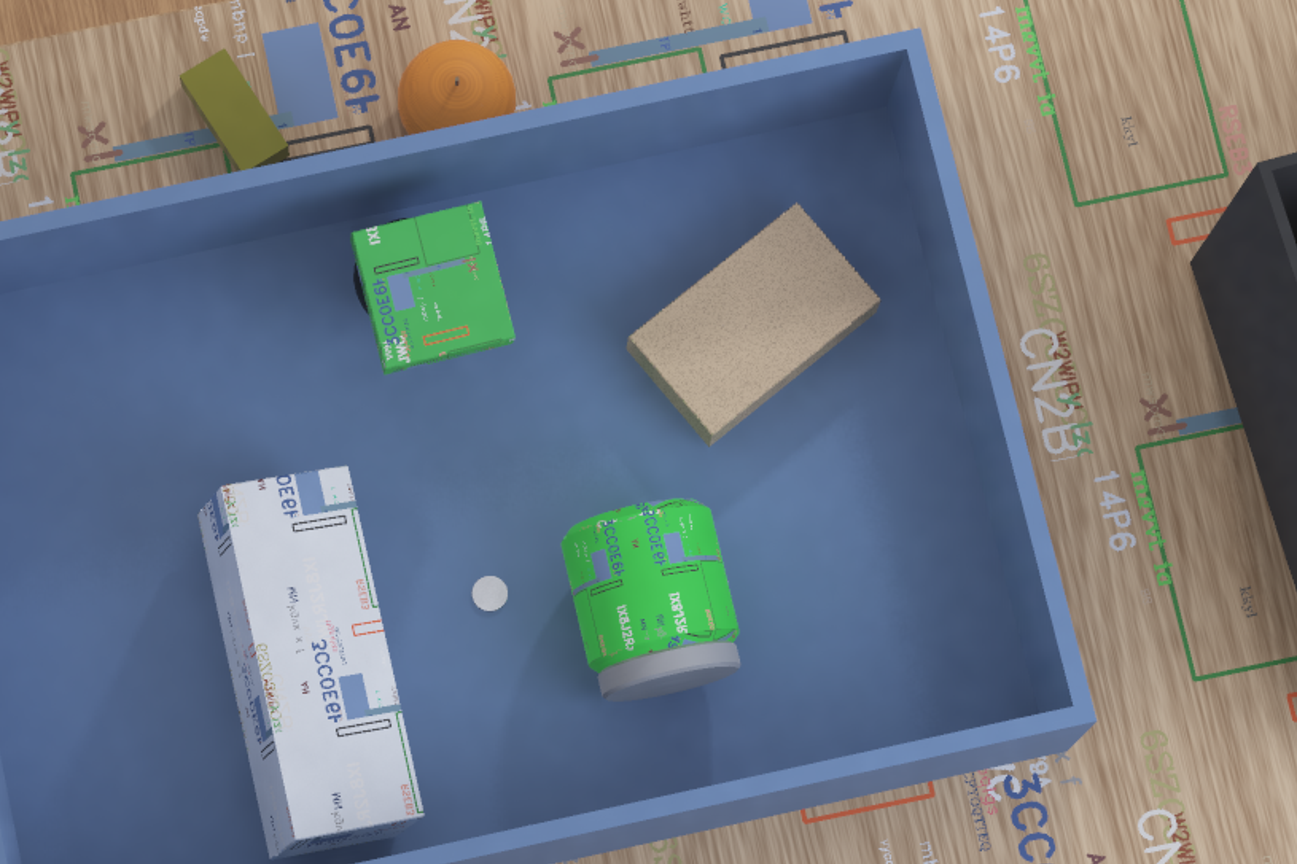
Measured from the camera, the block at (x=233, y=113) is 261 cm away.
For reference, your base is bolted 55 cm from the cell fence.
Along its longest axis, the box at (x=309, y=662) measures 21 cm.
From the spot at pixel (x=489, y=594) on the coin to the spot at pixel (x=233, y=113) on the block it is 32 cm.
